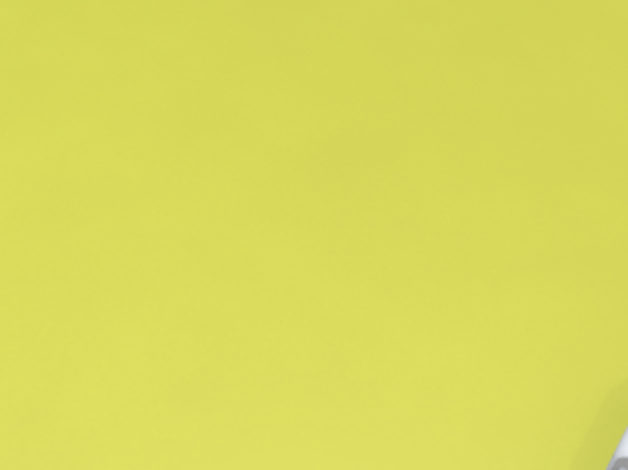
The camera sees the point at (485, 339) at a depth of 15 cm.
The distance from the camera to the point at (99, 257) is 15 cm.
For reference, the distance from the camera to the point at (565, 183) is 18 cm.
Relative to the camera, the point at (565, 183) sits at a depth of 18 cm.
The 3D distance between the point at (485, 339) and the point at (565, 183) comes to 4 cm.
